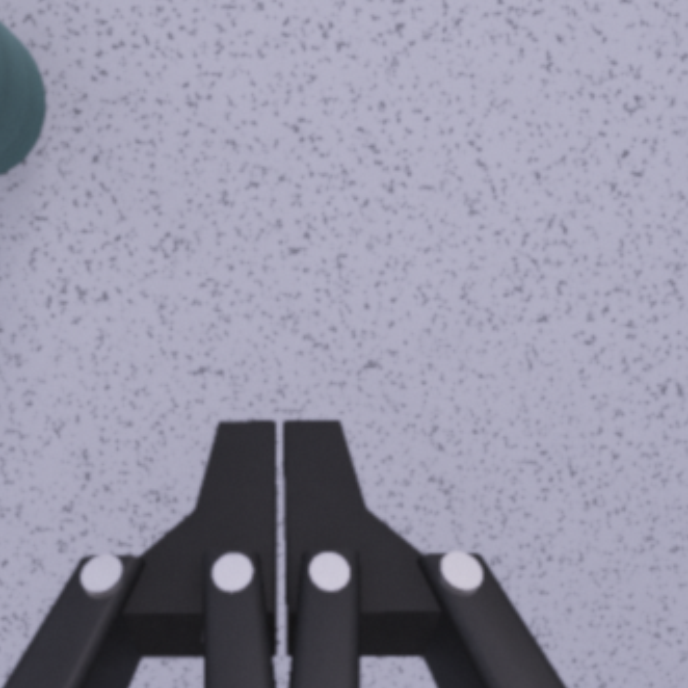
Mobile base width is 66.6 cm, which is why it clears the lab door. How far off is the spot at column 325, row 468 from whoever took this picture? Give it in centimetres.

about 7.8 cm

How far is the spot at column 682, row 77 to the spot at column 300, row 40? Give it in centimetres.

about 10 cm

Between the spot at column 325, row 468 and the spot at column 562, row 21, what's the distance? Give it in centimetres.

about 13.4 cm

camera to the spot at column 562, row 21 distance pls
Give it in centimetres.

about 14.7 cm

